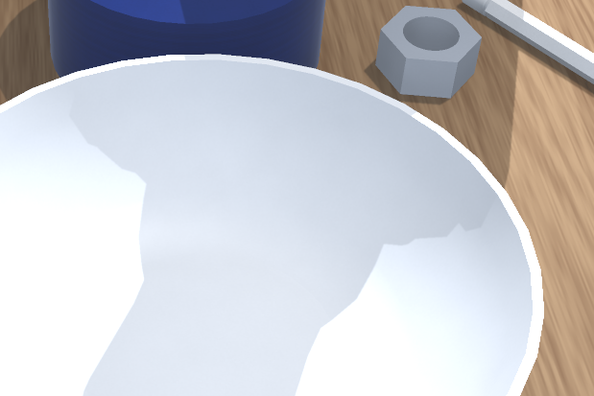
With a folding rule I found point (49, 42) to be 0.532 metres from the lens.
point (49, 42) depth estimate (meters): 0.532
